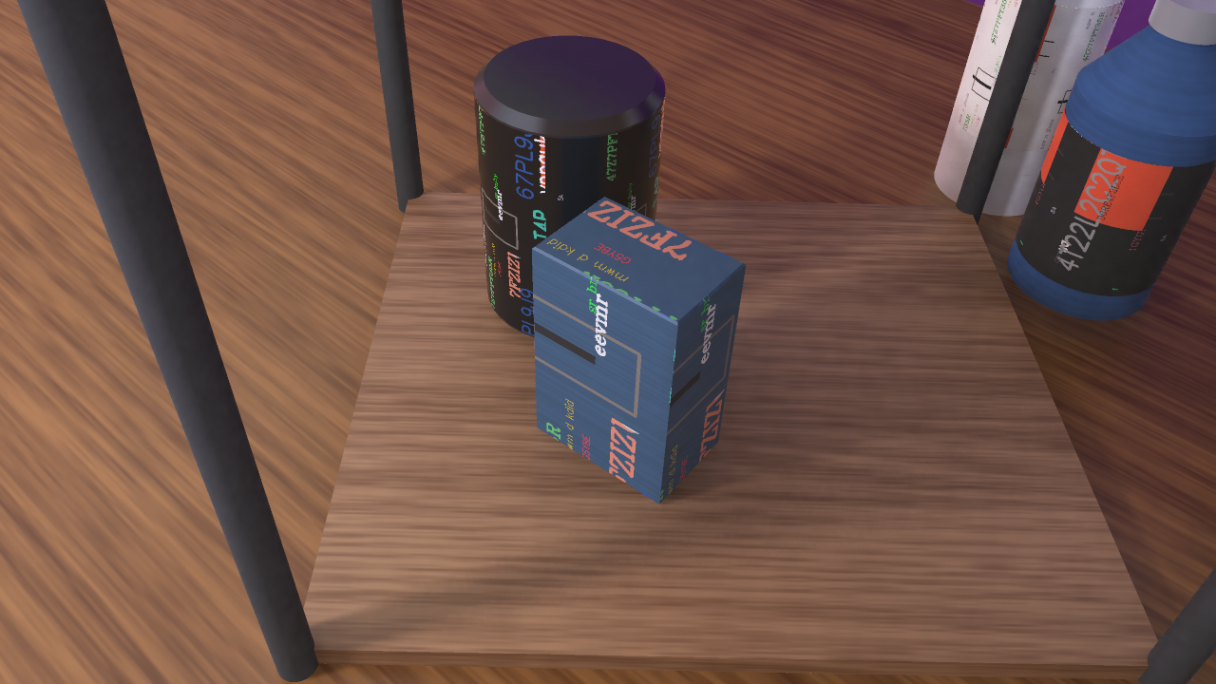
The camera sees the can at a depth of 36.6 centimeters.
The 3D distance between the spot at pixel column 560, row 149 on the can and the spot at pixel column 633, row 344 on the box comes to 8.2 centimeters.
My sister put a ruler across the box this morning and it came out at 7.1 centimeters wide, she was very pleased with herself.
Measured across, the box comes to 7.1 centimeters.
